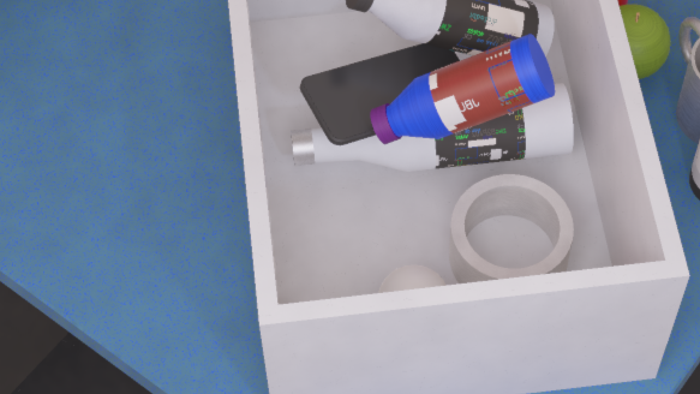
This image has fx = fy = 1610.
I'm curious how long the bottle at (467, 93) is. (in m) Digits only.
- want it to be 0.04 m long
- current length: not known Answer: 0.14
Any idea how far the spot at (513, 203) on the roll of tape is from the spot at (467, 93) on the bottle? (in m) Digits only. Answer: 0.14
